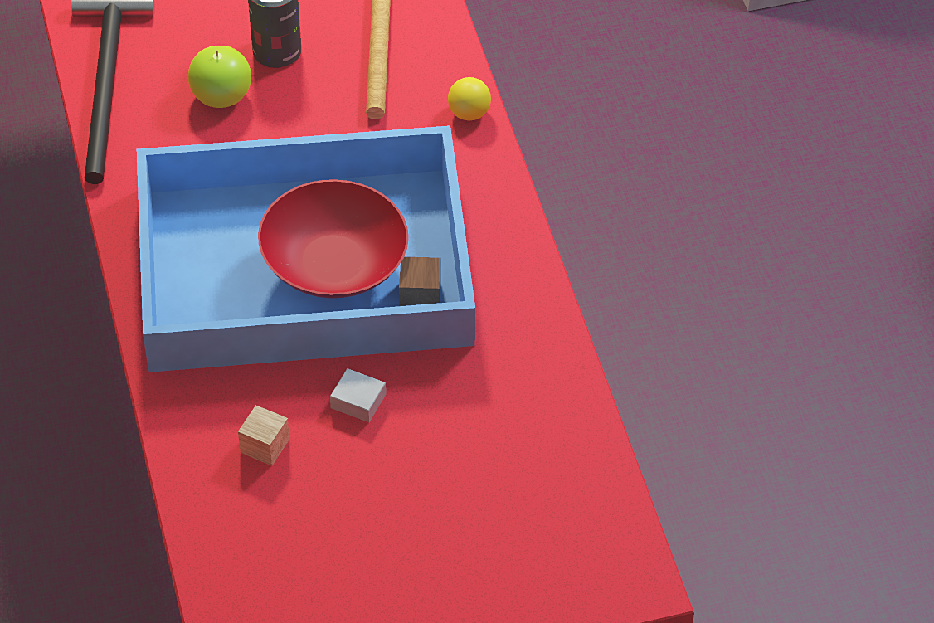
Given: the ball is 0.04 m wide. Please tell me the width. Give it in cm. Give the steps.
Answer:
True span = 4.0 cm, as given
No estimate is needed, so the answer is 4.0 cm.
